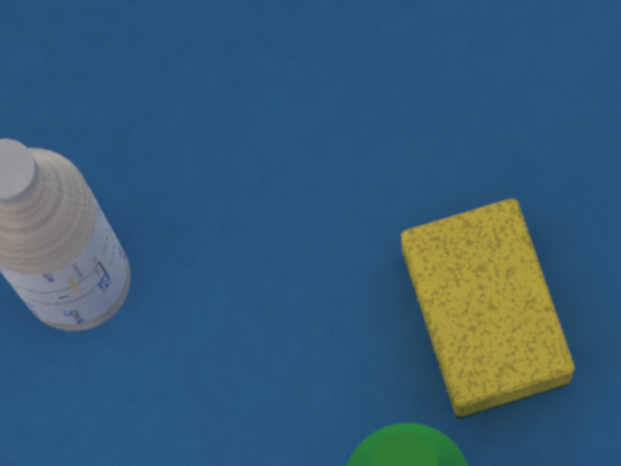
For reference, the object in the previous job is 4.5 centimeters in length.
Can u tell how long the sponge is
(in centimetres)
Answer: 11 centimeters
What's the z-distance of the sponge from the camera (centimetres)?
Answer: 109.2 centimeters
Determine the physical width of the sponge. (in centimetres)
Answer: 7.1 centimeters
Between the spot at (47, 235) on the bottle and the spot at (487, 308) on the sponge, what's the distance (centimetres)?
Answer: 25.1 centimeters
